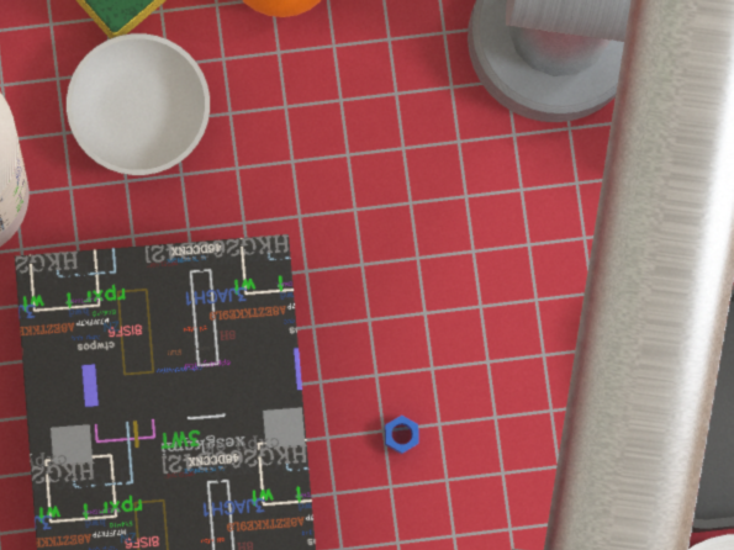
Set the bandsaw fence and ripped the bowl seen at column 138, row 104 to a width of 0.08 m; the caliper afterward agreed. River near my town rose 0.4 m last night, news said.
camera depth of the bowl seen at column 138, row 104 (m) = 1.79
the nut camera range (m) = 1.77
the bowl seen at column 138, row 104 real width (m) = 0.08
